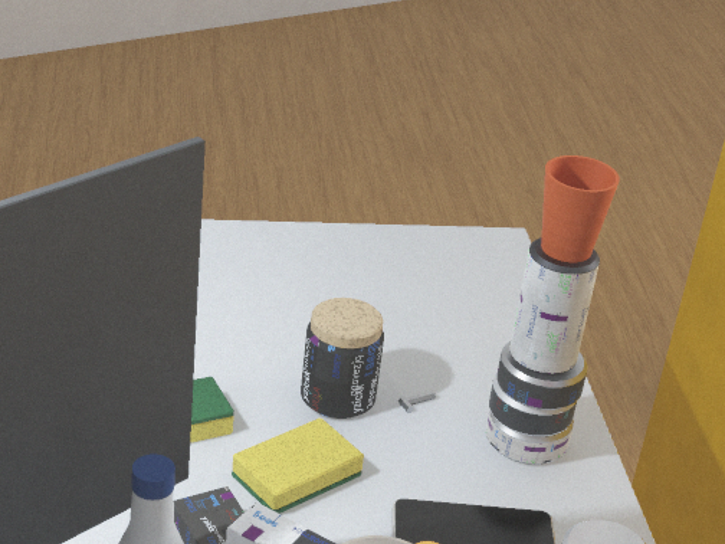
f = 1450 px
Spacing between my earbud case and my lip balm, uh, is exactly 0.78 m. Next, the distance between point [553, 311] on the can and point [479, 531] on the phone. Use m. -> The distance is about 0.21 m.
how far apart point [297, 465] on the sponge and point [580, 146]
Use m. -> roughly 2.66 m
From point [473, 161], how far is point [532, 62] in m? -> I get 0.7 m.
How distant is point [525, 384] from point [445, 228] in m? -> Somewhere around 0.46 m.
